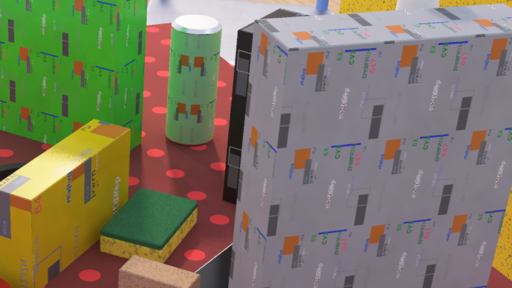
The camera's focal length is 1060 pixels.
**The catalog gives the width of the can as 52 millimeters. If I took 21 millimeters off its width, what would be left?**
31 millimeters

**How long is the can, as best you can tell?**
141 millimeters

